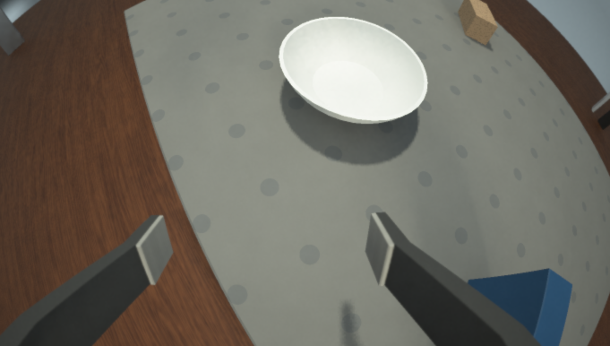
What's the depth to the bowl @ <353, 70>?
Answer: Approximately 23.9 cm.
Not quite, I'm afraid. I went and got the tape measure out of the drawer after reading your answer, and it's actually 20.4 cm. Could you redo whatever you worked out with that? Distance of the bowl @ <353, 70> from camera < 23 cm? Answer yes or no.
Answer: Yes.
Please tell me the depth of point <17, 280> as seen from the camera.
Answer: Approximately 53.7 cm.
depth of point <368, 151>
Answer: Approximately 17.8 cm.
